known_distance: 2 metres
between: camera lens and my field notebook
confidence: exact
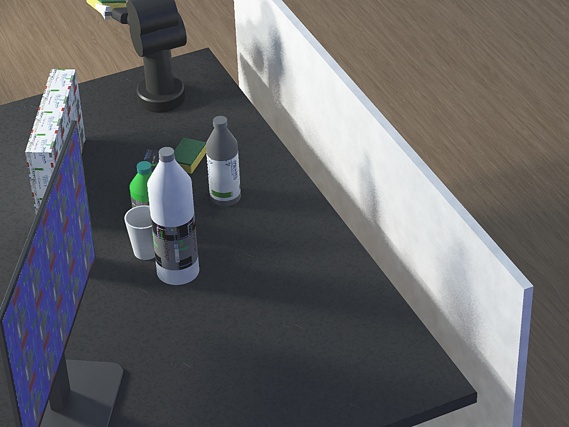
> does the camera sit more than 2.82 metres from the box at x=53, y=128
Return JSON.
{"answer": true}
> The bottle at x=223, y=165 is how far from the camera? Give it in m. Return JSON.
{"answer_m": 3.44}
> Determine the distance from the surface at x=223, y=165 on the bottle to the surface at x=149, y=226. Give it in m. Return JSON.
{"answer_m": 0.21}
